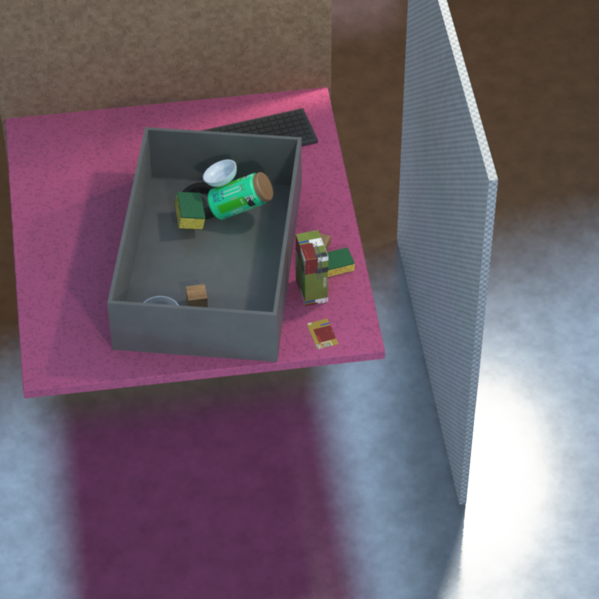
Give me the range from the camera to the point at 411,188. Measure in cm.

573 cm.

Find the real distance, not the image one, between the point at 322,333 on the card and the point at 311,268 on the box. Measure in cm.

17 cm.

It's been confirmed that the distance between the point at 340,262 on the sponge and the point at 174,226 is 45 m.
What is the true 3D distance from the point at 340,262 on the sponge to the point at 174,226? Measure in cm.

That 45 m doesn't fit this picture. I'd estimate 45 cm.

